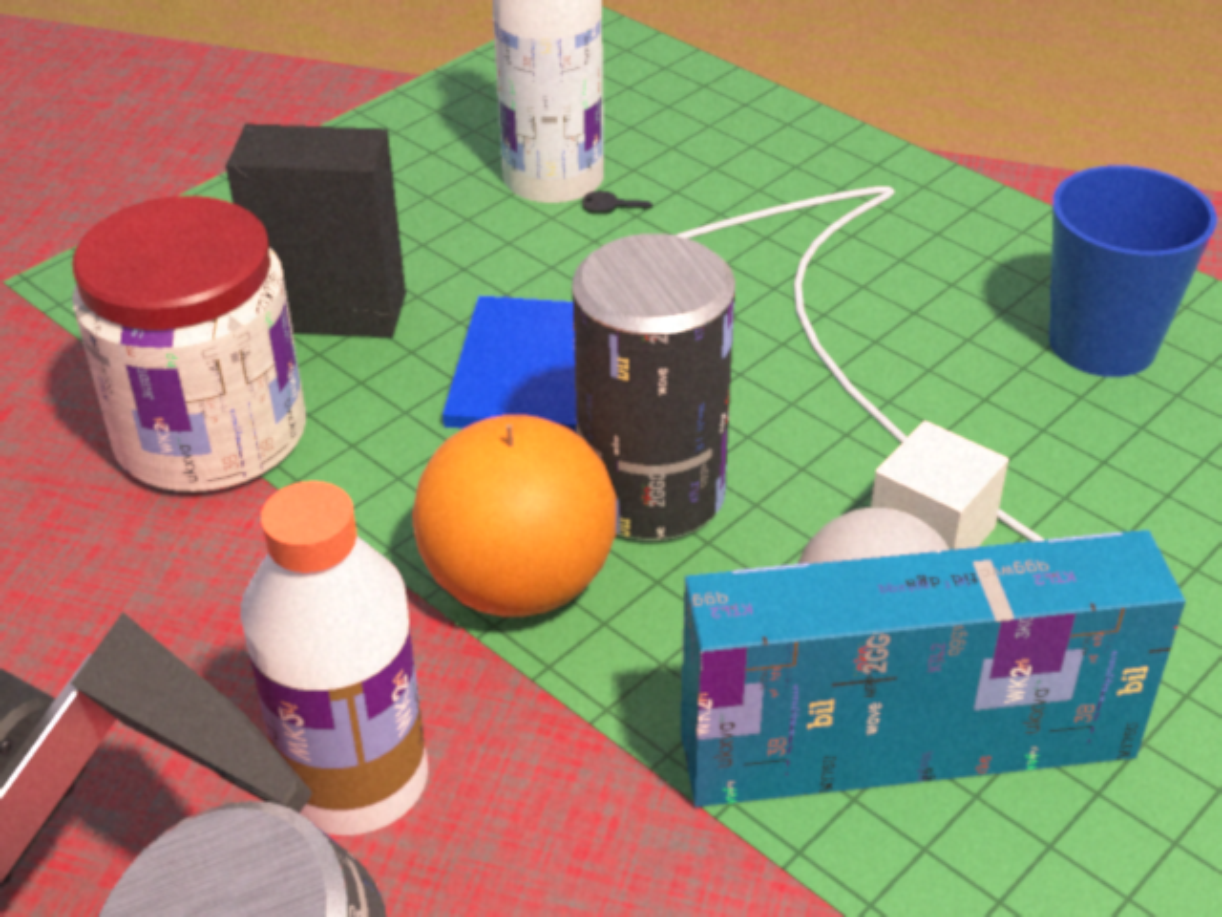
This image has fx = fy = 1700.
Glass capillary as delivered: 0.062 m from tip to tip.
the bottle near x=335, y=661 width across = 0.055 m
